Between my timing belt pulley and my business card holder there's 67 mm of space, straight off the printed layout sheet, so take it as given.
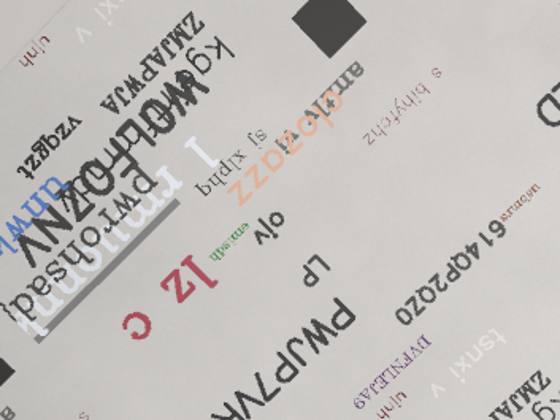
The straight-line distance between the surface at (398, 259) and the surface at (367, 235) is 12 mm.
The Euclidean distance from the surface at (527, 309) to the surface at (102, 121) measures 139 mm.
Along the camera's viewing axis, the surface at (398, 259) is 233 mm out.
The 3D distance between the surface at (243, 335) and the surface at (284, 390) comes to 22 mm.
